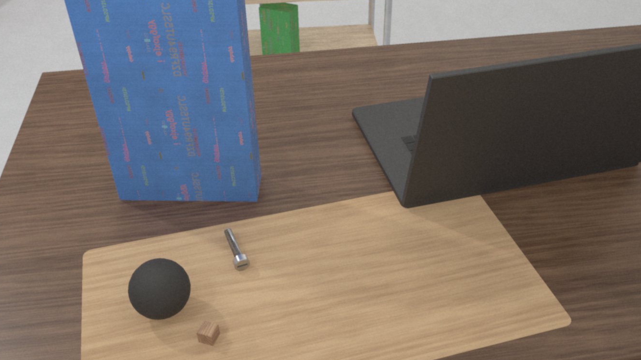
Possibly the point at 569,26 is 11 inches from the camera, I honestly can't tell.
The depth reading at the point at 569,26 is 104 inches.
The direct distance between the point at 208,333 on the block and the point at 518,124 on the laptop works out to 17 inches.
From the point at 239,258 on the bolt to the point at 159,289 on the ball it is 5 inches.
